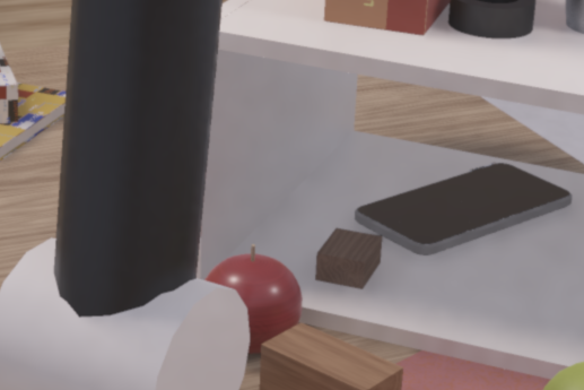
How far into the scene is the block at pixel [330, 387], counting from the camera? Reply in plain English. The block at pixel [330, 387] sits about 86.6 cm away.
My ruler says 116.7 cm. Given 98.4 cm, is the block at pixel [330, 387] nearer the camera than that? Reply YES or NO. NO
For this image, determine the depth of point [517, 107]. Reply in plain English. 428.1 cm from the camera.
